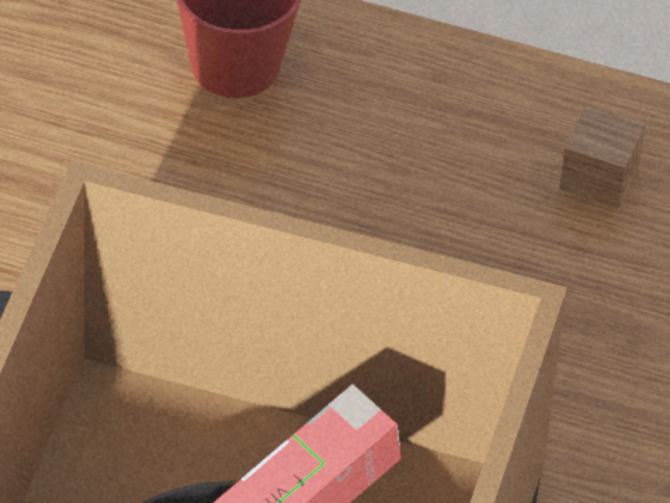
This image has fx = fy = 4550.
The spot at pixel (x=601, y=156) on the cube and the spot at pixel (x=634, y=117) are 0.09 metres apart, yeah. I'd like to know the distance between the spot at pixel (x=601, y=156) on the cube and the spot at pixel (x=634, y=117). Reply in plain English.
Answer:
I'll go with the given 0.09 metres.
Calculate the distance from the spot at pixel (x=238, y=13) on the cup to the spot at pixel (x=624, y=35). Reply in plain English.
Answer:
Straight line: 1.21 metres.
